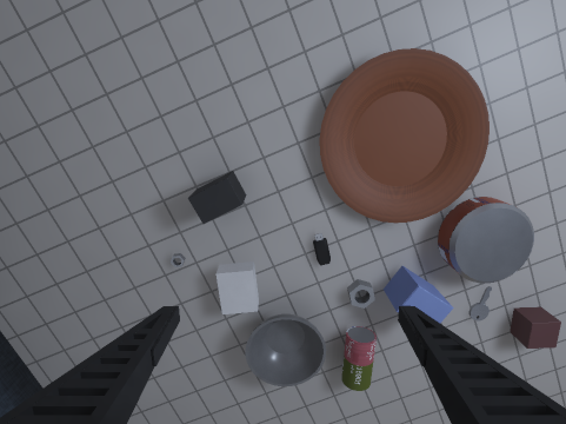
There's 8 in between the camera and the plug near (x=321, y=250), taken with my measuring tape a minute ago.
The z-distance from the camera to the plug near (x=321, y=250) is 8 in.
